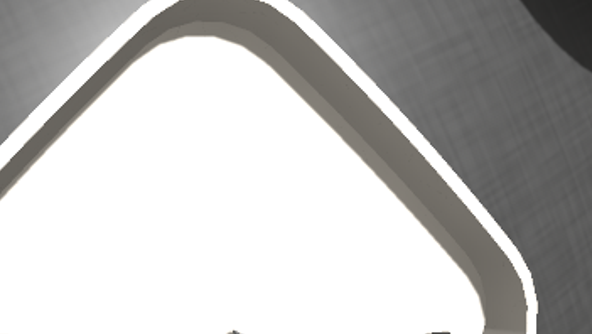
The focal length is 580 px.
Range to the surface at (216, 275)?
14.4 cm or so.
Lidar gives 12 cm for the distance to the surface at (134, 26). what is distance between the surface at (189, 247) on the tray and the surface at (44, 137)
Straight line: 4.4 cm.
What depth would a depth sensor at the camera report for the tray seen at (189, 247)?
The camera is 13.8 cm from the tray seen at (189, 247).
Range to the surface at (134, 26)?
Based on your figure, 12 cm.
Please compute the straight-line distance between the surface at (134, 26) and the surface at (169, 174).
It comes to 3.8 cm.
